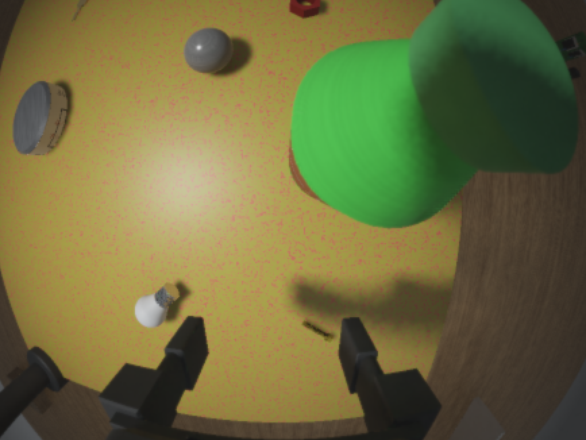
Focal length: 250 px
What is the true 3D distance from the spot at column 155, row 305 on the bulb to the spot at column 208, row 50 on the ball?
0.209 m.

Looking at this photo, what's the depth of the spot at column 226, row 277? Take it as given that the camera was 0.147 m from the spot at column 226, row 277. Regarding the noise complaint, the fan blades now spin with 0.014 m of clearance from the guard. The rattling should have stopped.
0.147 m.

